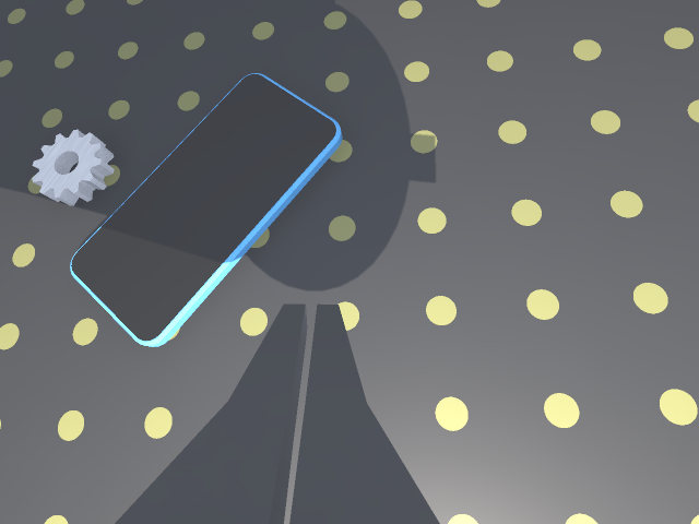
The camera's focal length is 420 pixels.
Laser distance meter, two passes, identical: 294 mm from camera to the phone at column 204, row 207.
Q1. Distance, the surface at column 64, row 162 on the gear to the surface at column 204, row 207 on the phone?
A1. In the real scene, the surface at column 64, row 162 on the gear and the surface at column 204, row 207 on the phone are separated by 133 mm, point to point.

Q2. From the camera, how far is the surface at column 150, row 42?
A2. Seen from the camera, the surface at column 150, row 42 lies at a depth of 363 mm.

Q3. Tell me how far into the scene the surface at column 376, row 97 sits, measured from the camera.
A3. The camera sees the surface at column 376, row 97 at a depth of 315 mm.

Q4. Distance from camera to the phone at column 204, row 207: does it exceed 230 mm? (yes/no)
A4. yes

